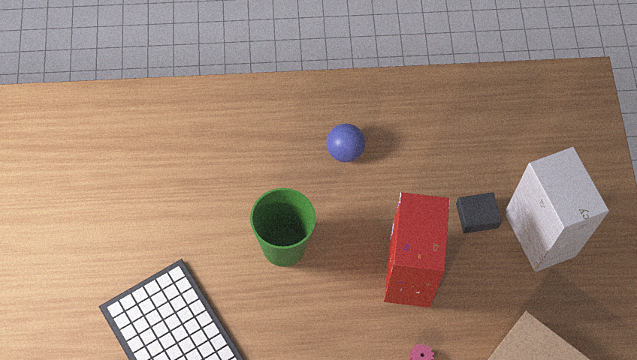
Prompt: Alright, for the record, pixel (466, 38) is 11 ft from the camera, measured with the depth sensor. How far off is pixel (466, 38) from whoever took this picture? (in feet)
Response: 11

